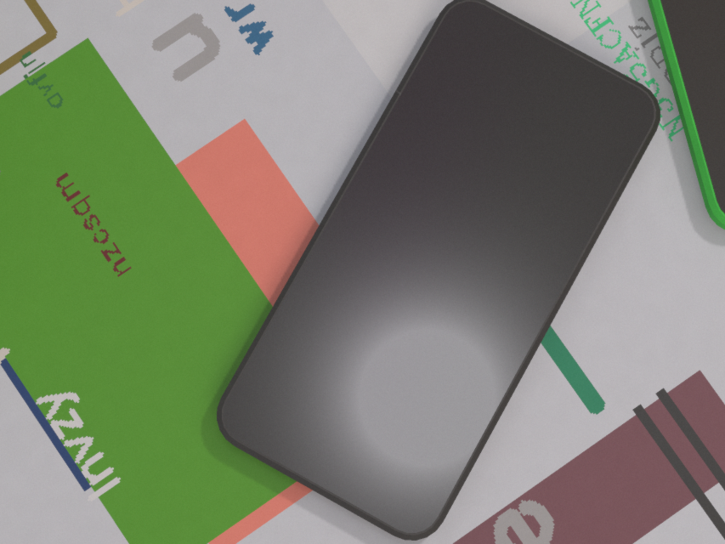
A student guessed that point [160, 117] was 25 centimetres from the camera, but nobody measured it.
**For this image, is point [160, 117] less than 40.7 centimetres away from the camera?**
No

